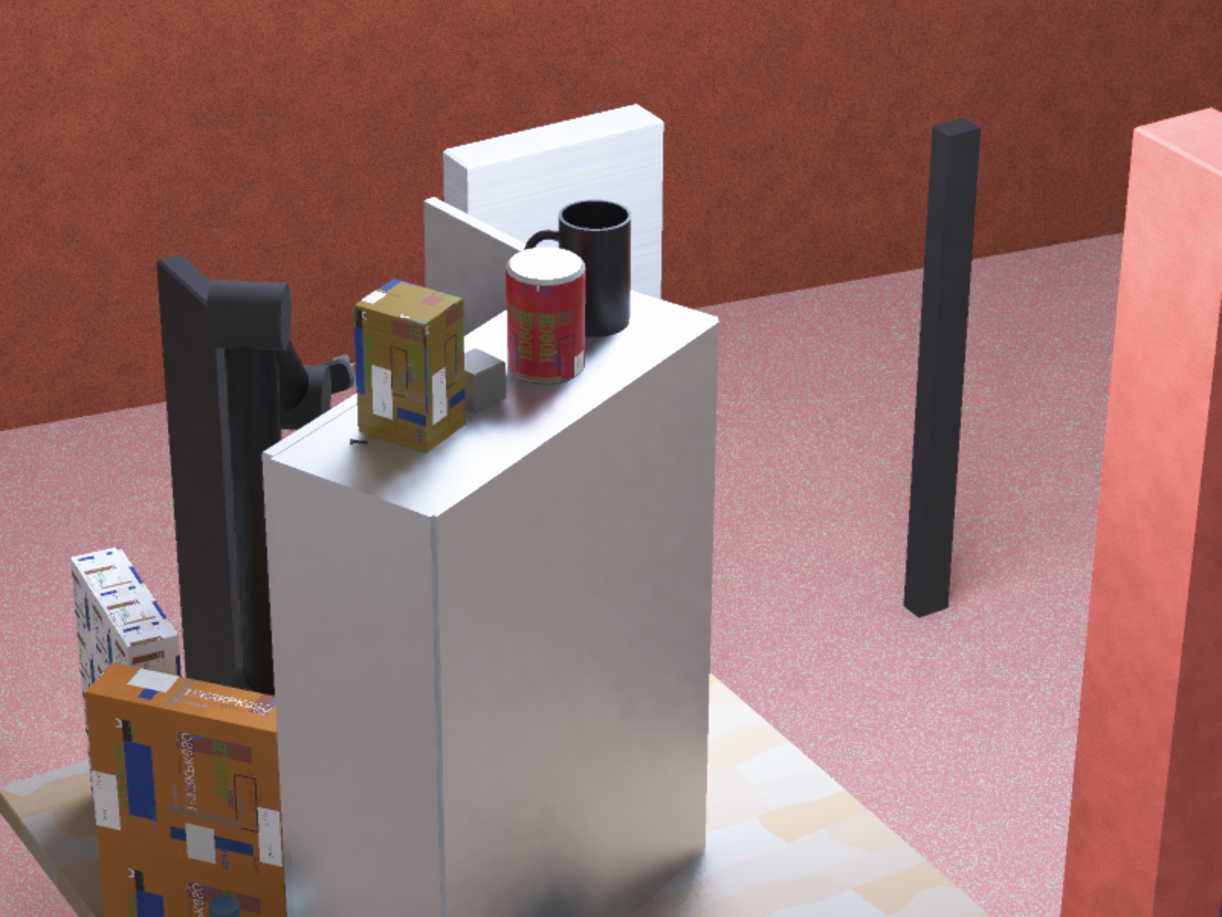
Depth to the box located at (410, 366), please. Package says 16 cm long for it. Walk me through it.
Actual size = 16.0 cm (your figure)
Opposite edges: (408, 283), (411, 448)
Size in pixels = √((411 - 408)² + (448 - 283)²) = 165 px
Focal length ≈ 3200 px
Distance from the camera = focal length × actual size / size in pixels = 3200 × 16.0 / 165 = 310.3 cm
